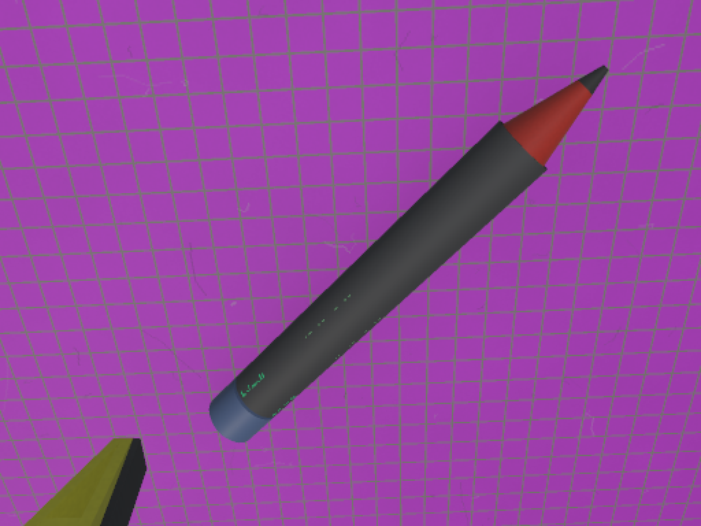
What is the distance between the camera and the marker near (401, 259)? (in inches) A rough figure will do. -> The camera is 6 inches from the marker near (401, 259).
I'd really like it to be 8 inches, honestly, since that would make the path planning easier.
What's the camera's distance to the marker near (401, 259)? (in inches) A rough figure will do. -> Somewhere near 6 inches.
